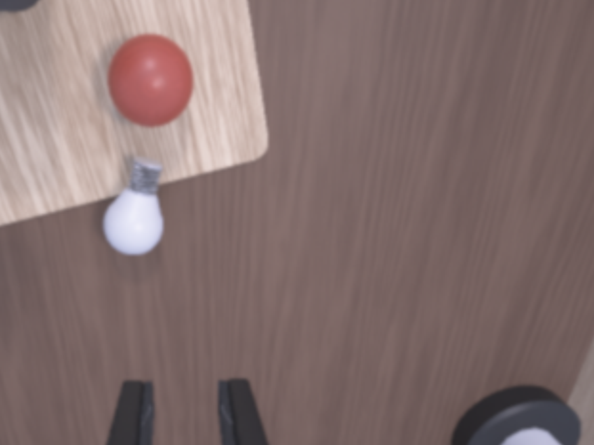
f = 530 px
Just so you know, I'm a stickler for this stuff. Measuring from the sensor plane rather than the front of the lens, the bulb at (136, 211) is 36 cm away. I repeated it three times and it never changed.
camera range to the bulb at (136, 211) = 36 cm
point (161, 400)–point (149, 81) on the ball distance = 29 cm
